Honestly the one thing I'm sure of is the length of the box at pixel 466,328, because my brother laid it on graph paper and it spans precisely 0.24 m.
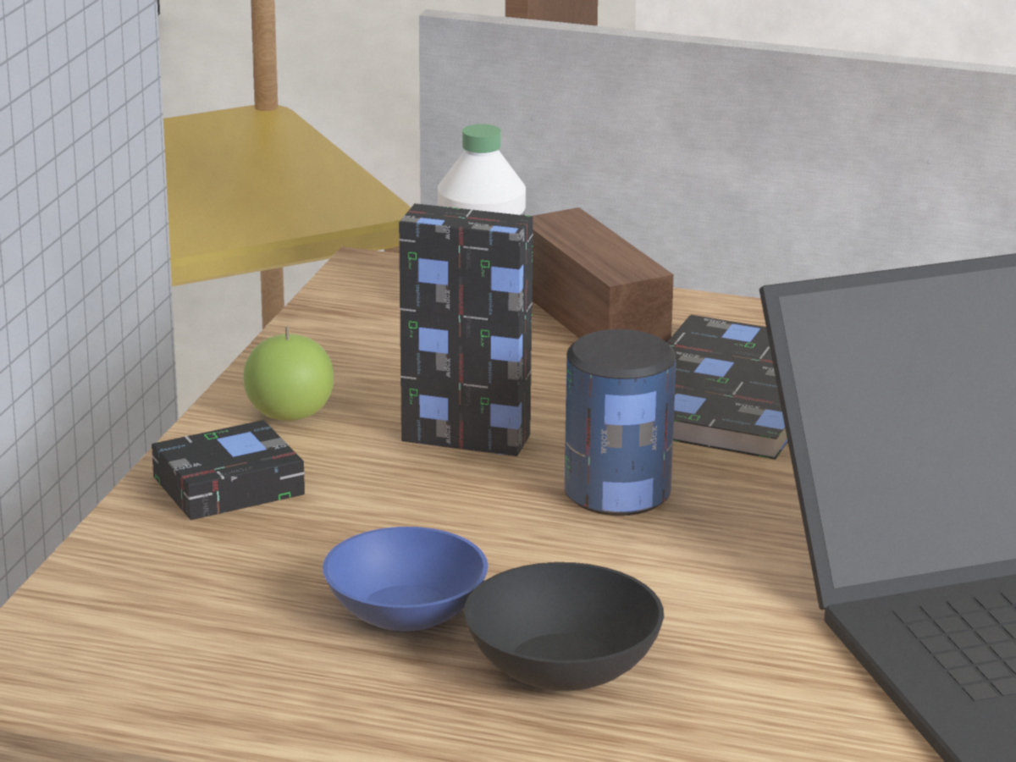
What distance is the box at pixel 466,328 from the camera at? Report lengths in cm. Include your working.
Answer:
Physical size ≈ 24.0 cm, as given
Edges: (463, 449), (466, 209)
Apparent size = √((466 − 463)² + (449 − 209)²) = 240 px
Focal length ≈ 2660 px
Distance from the camera = focal length × physical size / apparent size = 2660 × 24.0 / 240 = 266.0 cm
